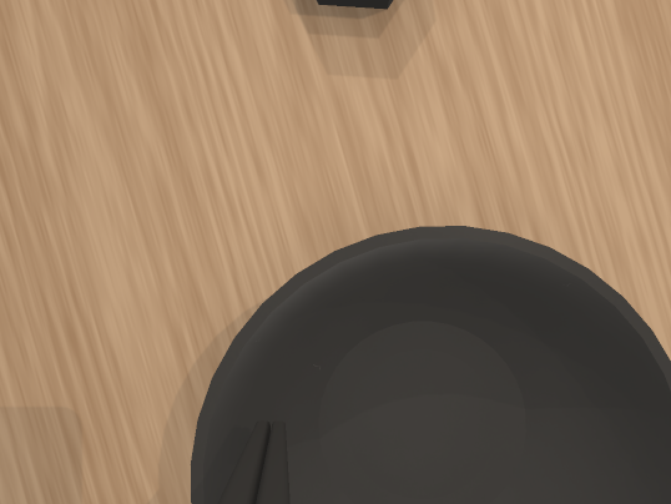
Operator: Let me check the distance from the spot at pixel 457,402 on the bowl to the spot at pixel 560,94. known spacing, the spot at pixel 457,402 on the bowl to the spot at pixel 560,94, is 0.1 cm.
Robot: I think there's been a mix-up: it looks like 0.104 metres, not 0.1 cm.
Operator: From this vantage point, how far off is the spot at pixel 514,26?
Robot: 0.169 metres
